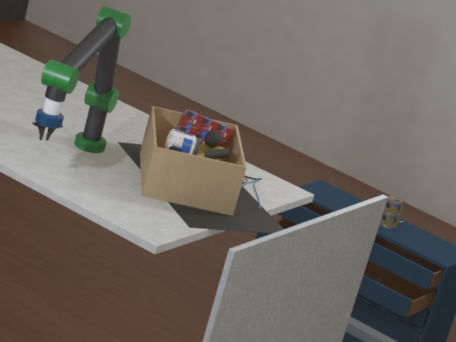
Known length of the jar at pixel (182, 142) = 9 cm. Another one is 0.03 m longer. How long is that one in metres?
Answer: 0.12 m.
